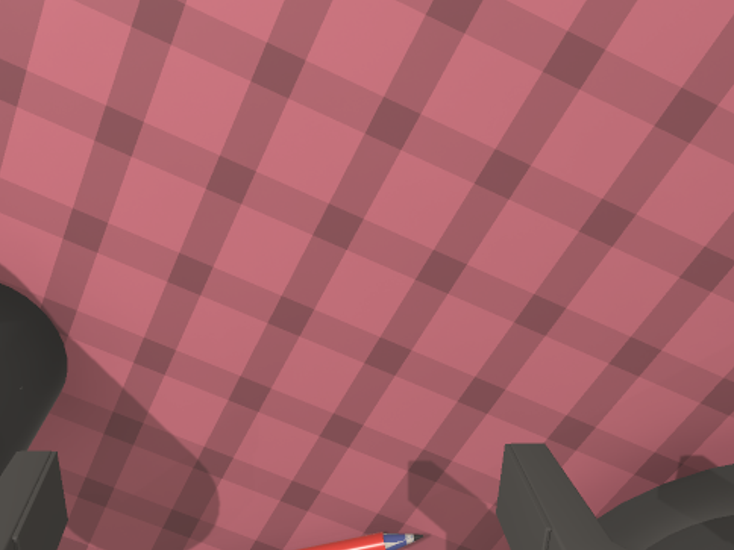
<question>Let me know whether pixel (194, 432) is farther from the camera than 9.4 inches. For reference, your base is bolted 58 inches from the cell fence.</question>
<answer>Yes.</answer>
